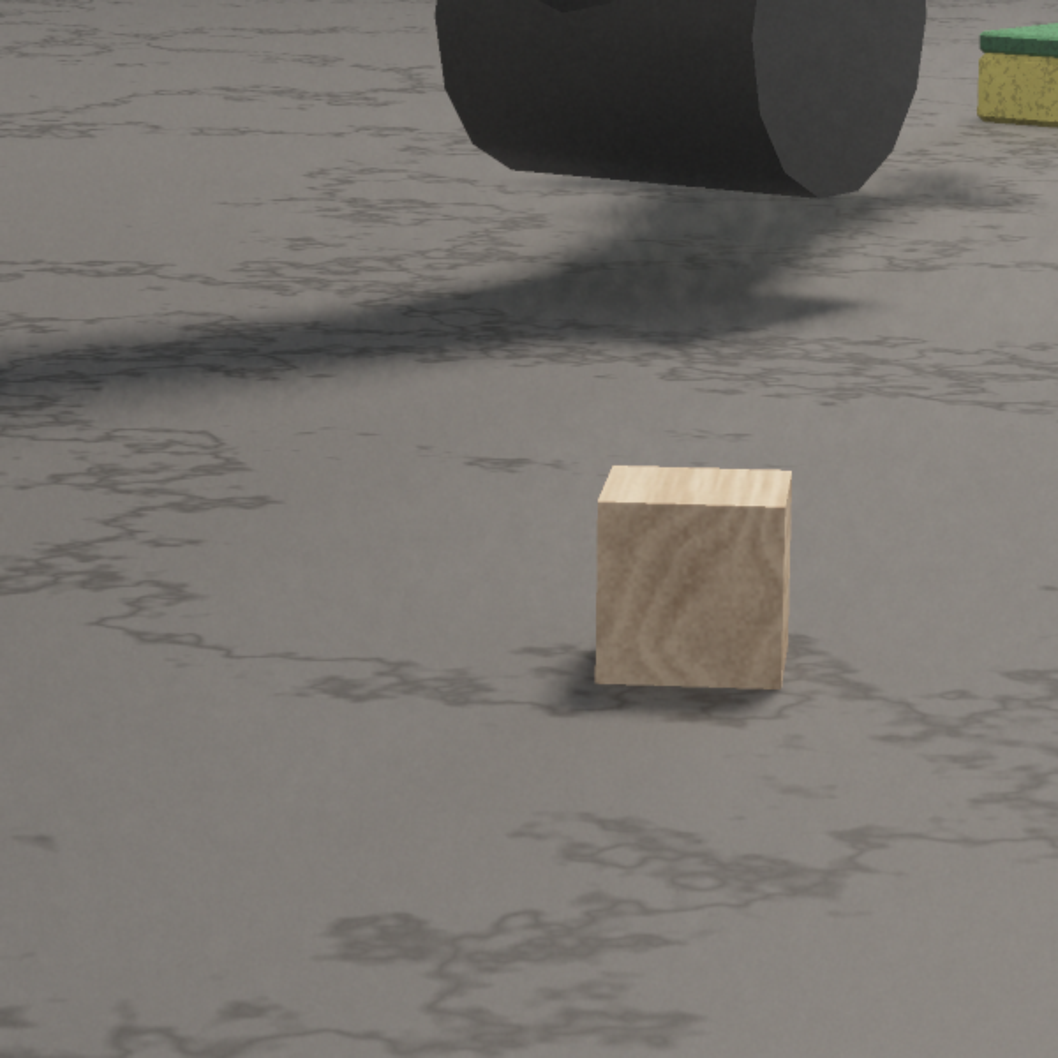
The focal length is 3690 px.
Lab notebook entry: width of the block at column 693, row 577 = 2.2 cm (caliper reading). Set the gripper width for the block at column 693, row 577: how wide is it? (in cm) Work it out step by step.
Actual span ≈ 2.2 cm (your figure)
So the width is 2.2 cm.
